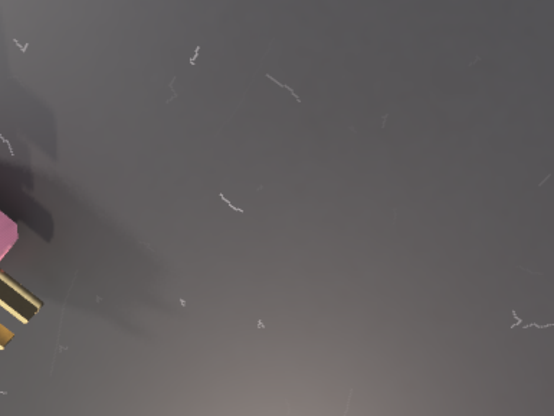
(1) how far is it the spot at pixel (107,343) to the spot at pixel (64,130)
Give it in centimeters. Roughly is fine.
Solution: 7 centimetres
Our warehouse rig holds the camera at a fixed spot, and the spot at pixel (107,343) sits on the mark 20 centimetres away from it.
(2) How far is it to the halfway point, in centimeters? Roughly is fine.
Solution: 10 centimetres
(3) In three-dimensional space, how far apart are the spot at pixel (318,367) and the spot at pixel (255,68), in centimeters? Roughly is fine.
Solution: 9 centimetres
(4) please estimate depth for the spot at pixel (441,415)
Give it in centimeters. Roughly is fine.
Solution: 19 centimetres
